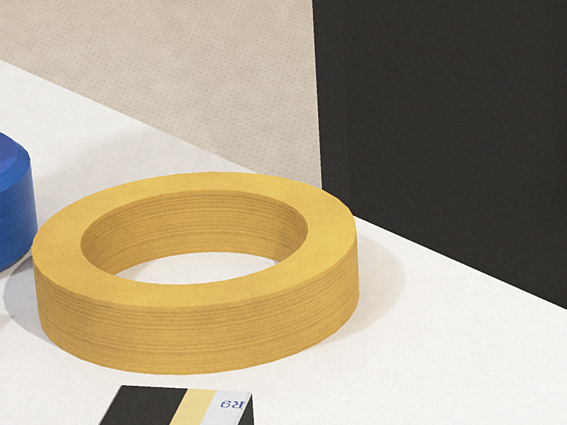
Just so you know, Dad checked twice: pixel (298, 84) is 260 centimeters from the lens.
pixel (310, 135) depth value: 245.1 centimeters
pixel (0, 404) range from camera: 52 centimeters
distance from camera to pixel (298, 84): 260 centimeters
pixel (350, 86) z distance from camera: 174.3 centimeters
